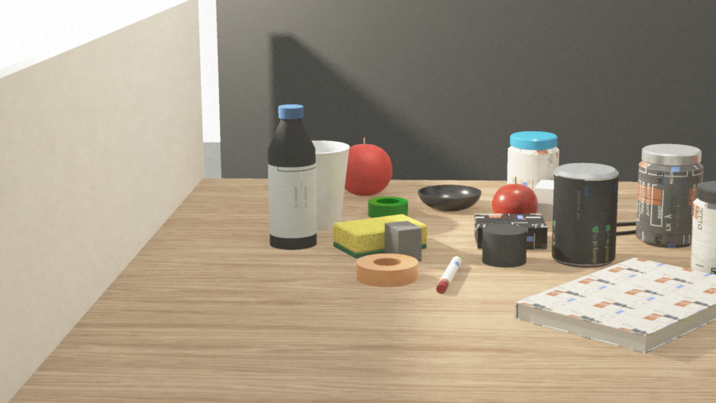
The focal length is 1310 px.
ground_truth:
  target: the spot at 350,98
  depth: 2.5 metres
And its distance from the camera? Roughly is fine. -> 2.5 metres from the camera.
